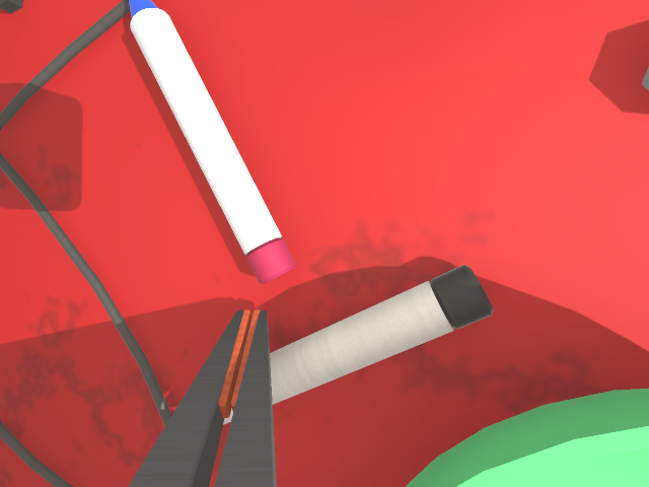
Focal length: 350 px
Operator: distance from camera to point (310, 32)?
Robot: 10.3 cm
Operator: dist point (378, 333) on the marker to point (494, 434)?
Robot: 3.6 cm
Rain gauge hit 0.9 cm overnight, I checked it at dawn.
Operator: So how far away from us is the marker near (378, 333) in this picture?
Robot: 9.2 cm
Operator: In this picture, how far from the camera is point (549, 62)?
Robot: 8.9 cm
